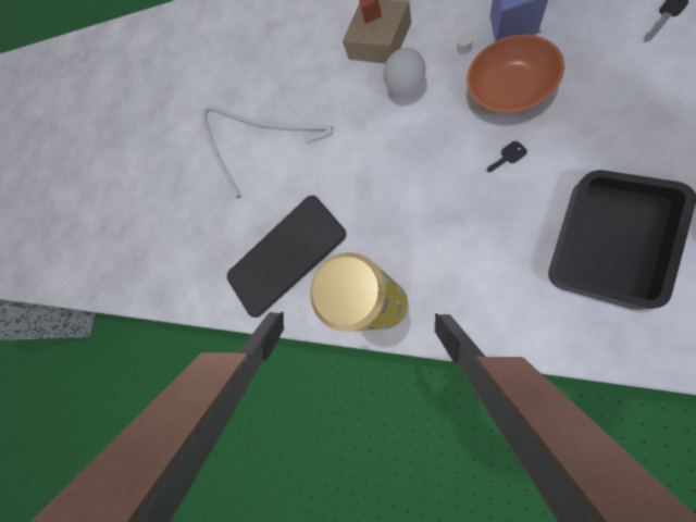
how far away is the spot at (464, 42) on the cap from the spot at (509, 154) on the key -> 5.7 inches.
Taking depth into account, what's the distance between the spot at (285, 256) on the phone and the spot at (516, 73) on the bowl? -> 12.8 inches.
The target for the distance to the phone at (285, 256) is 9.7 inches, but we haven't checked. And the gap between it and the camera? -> 14.2 inches.
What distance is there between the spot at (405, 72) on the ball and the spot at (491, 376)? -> 13.1 inches.
